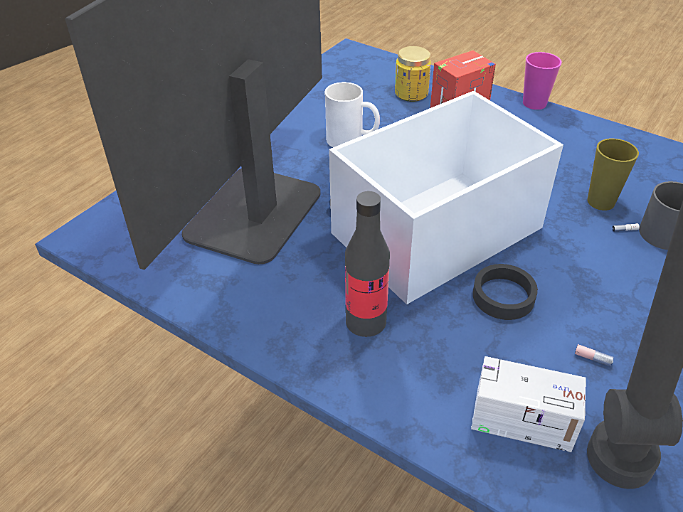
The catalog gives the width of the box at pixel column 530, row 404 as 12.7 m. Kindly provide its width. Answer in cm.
12.7 m can't be right. It looks like about 12.7 centimeters.
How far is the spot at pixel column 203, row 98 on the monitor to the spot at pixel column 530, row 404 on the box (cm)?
58.1 centimeters
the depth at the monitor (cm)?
91.7 centimeters
